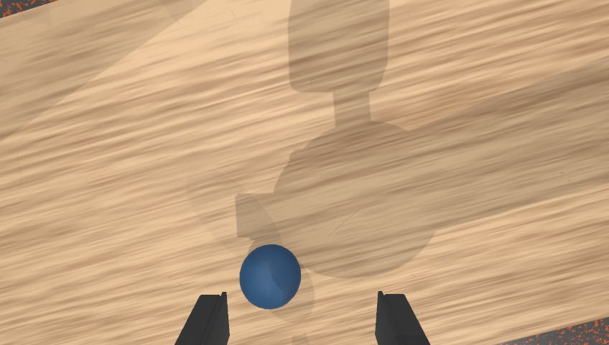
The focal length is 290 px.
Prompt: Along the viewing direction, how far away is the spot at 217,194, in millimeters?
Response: around 157 millimetres

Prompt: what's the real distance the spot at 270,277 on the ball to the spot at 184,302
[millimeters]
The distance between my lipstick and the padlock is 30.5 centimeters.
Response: around 71 millimetres

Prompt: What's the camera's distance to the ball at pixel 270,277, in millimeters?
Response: around 137 millimetres

